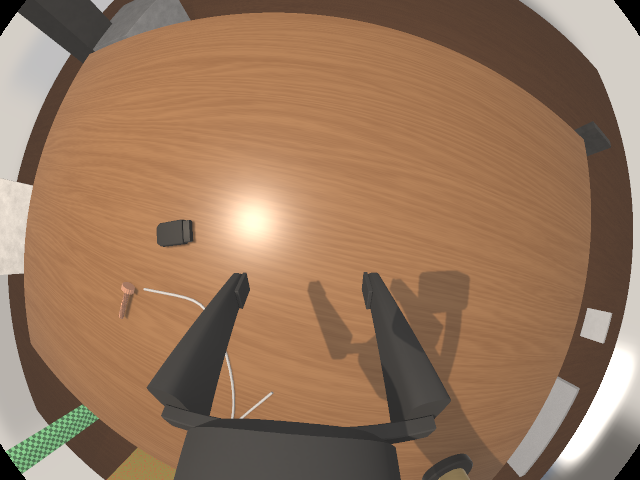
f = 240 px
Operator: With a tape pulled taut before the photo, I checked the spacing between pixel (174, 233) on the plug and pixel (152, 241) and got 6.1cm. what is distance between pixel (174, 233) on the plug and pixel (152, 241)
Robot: 6.1cm
